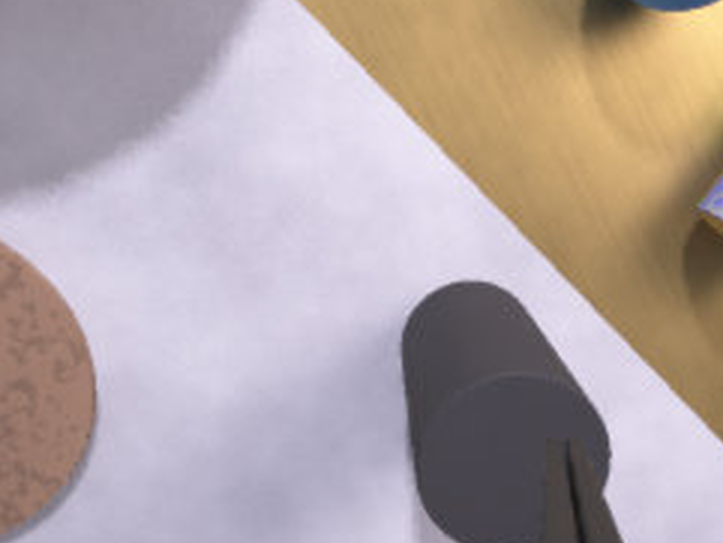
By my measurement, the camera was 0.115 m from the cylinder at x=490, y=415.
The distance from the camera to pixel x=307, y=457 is 0.18 m.
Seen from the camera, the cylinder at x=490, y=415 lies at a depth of 0.115 m.
